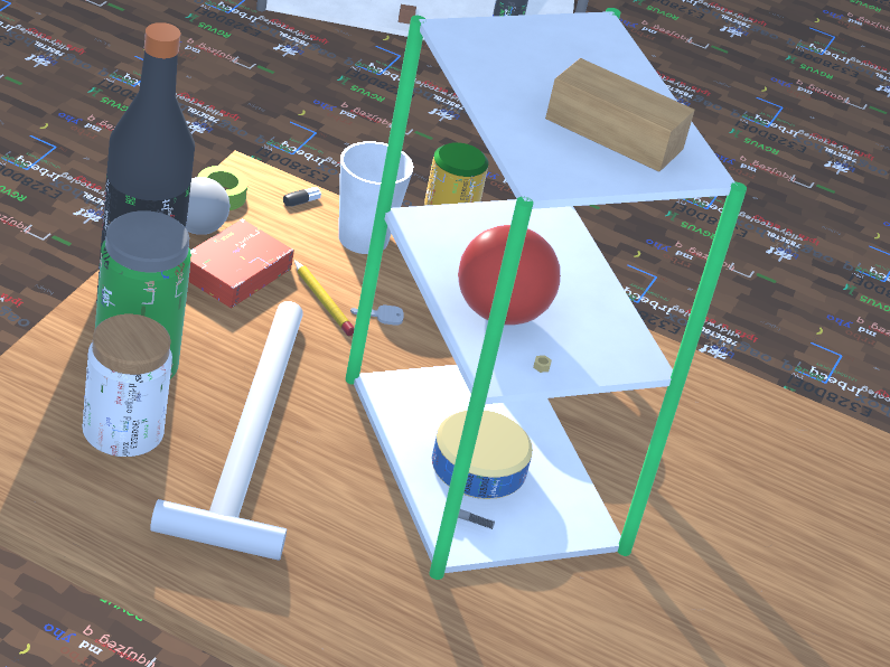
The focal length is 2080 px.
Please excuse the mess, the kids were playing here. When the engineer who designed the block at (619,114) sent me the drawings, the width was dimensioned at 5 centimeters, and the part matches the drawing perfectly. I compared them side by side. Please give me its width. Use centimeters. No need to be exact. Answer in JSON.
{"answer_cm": 5}

